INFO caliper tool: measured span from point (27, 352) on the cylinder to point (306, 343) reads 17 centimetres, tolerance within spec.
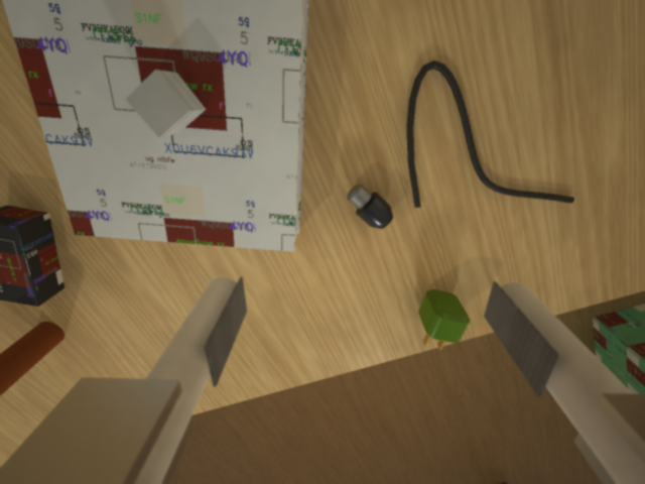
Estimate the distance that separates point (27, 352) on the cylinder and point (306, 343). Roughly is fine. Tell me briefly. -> Point (27, 352) on the cylinder and point (306, 343) are 17 centimetres apart.
